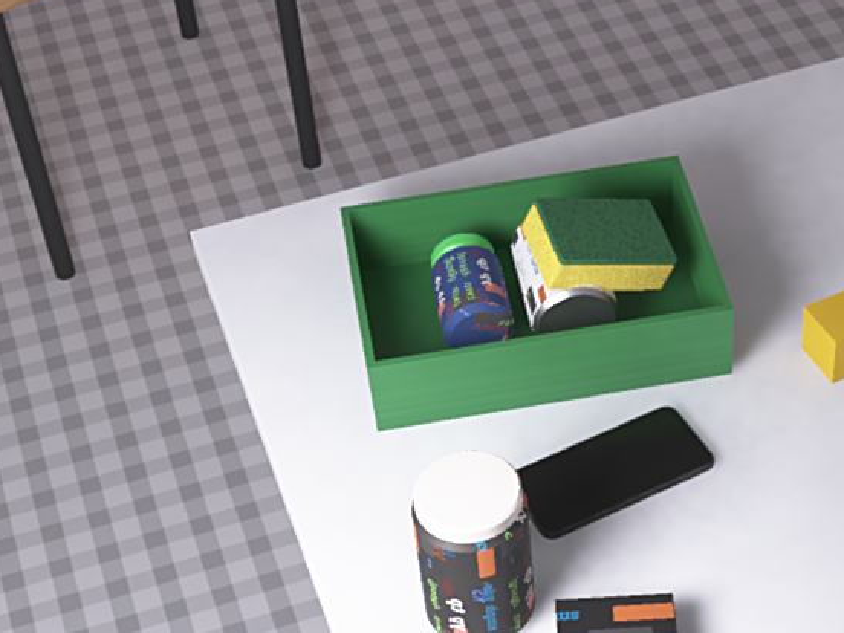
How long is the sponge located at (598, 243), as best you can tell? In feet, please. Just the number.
0.4
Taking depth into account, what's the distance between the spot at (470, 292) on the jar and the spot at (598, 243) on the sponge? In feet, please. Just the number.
0.4
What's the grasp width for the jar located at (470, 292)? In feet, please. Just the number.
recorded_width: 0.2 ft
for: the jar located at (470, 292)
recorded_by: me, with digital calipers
0.2
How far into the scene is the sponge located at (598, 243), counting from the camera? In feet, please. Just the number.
5.8
